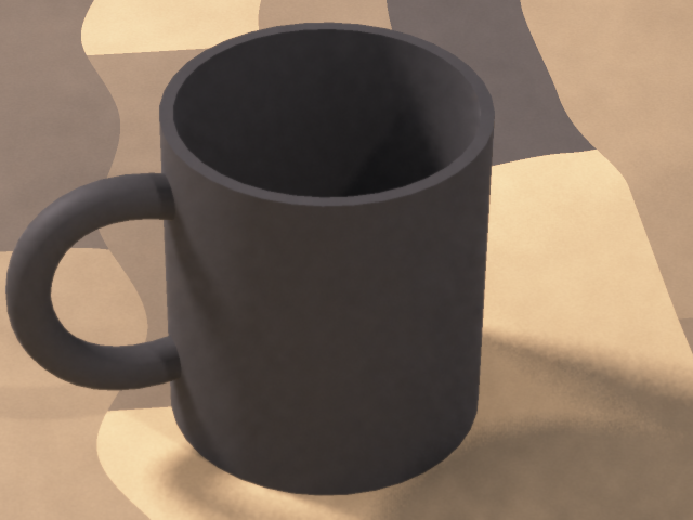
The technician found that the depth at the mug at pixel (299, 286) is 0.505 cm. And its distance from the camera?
It looks closer to 0.505m, so I'd double-check that 0.505 cm.
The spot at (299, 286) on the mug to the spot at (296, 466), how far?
Looks like 0.05m.
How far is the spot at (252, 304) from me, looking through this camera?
Close to 0.512m.
